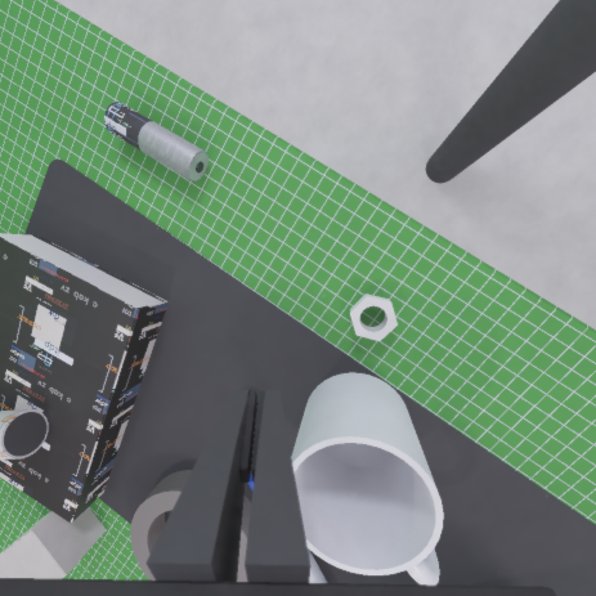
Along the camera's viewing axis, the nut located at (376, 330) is 0.198 m out.
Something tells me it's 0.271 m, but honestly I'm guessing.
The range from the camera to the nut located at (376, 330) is 0.198 m.
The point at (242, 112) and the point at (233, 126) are 0.94 m apart.
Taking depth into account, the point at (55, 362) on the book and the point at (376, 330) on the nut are 0.23 m apart.
